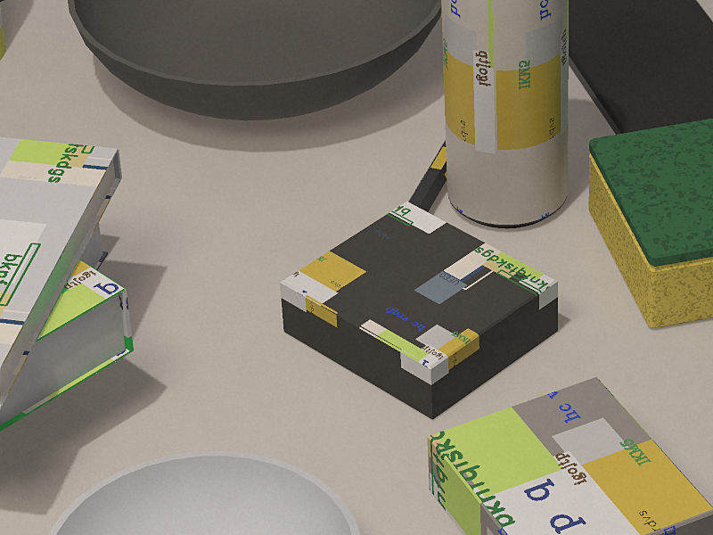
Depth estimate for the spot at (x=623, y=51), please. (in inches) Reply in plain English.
The distance between the lens and the spot at (x=623, y=51) is 49 in.
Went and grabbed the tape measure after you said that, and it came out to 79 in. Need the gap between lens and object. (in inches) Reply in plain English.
The camera is separated from the spot at (x=623, y=51) by 79 in.
